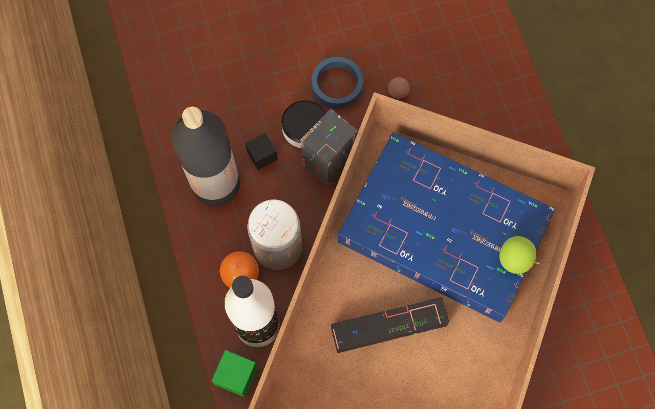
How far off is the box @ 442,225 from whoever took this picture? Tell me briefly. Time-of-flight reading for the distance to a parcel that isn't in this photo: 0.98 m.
The camera is 1.65 m from the box @ 442,225.
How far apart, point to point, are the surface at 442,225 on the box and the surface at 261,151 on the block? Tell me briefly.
That's roughly 0.35 m.
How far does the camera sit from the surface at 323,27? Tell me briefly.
It's about 1.83 m away.
